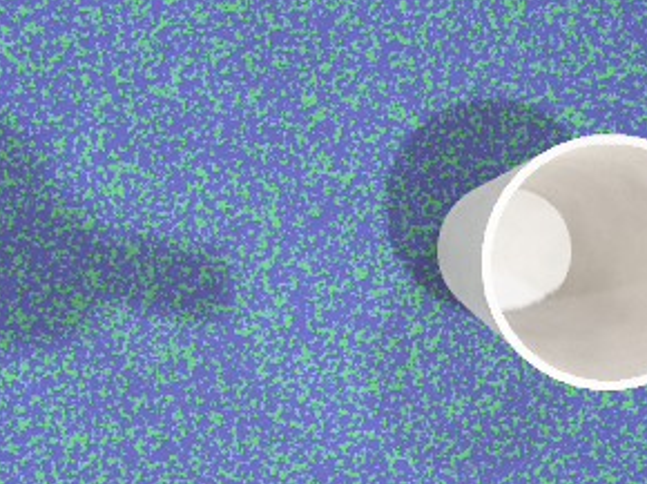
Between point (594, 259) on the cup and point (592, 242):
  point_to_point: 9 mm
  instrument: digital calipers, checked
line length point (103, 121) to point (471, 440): 257 mm
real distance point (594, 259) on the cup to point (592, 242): 9 mm
